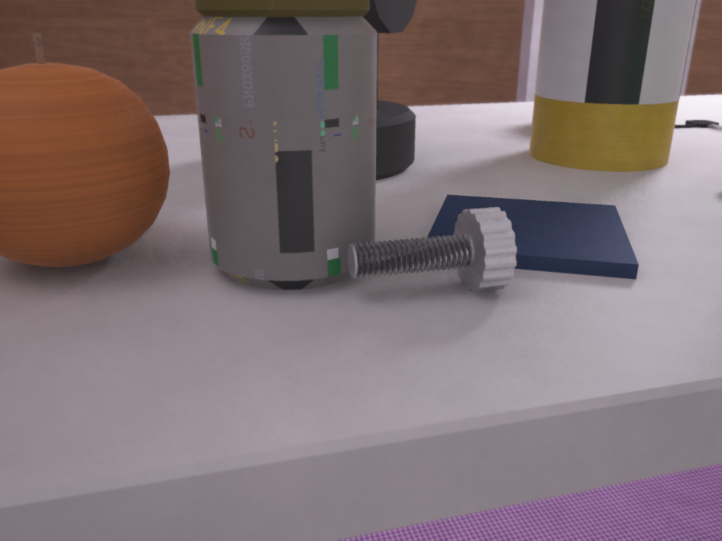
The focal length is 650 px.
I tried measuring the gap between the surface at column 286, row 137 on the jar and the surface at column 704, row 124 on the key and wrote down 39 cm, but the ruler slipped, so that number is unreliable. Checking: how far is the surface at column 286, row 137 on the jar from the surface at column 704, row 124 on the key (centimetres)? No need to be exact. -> 46 cm
